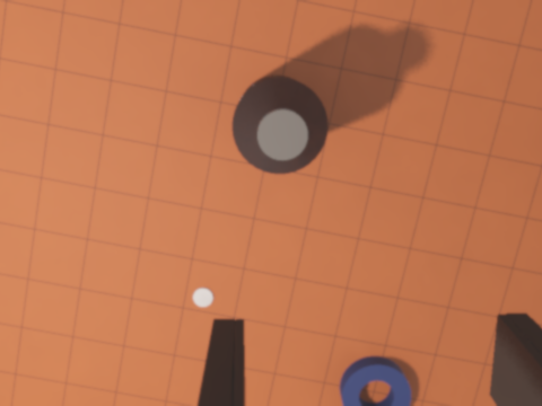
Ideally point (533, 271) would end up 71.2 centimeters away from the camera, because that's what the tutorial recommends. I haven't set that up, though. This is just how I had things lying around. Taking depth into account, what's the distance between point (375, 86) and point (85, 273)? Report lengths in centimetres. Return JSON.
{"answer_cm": 30.5}
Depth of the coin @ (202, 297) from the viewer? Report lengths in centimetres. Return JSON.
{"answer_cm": 59.9}
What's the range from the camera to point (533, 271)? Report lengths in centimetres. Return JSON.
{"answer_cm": 60.1}
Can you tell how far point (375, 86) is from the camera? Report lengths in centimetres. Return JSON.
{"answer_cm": 56.5}
